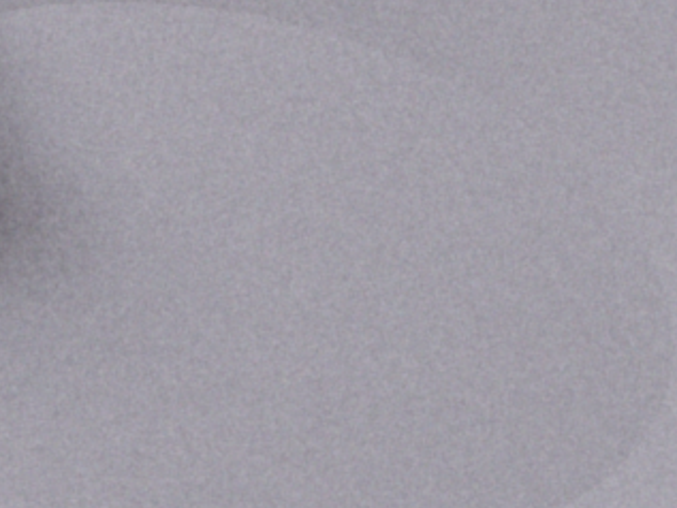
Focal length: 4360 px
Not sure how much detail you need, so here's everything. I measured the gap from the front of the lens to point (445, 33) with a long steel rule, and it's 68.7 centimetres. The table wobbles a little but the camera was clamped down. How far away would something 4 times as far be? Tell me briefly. It works out to 274.8 centimetres.
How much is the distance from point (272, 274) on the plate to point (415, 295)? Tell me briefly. 2.1 centimetres
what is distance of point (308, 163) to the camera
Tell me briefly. 65.5 centimetres.
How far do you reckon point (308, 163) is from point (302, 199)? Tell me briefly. It comes to 1 centimetre.
